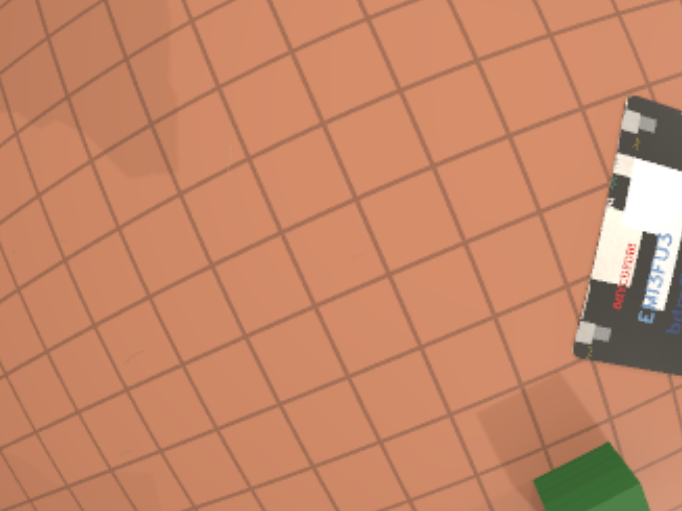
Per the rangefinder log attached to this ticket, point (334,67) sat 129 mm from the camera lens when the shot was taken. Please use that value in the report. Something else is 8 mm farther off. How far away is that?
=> 137 mm
